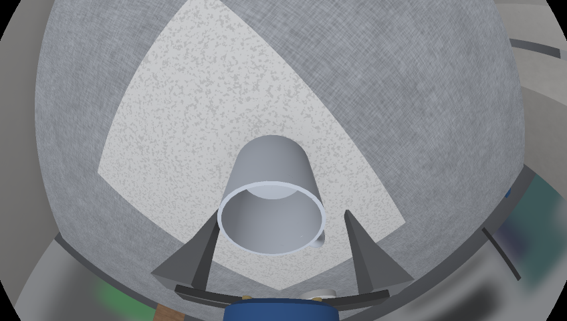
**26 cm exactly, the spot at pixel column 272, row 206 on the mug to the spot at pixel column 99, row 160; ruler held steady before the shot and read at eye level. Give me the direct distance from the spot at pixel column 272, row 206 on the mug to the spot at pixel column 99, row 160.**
26 cm

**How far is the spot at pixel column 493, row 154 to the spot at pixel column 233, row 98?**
45.7 cm

